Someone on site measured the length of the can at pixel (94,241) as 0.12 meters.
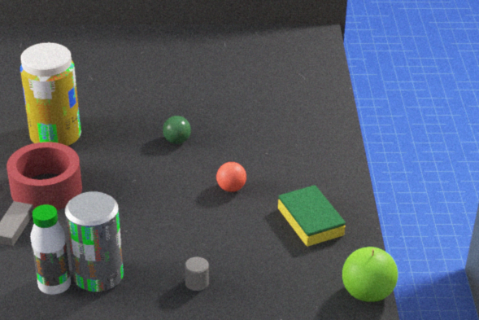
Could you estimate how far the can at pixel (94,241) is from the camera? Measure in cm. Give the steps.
Actual size ≈ 12.0 cm, as given
Edges: (89, 192), (101, 291)
Apparent size = √((101 − 89)² + (291 − 192)²) = 100 px
Focal length ≈ 1070 px
Distance from the camera = focal length × actual size / apparent size = 1070 × 12.0 / 100 = 128.4 cm
